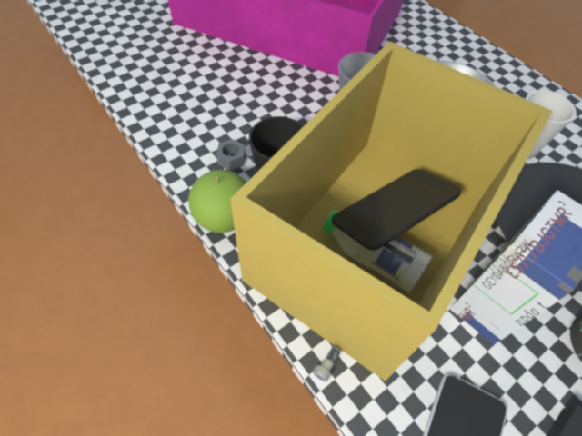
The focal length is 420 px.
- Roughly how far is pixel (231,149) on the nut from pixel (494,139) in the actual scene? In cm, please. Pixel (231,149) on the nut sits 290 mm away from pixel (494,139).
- 29cm.
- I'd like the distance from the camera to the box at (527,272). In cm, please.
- 31cm.
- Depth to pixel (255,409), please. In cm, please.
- 84.5cm.
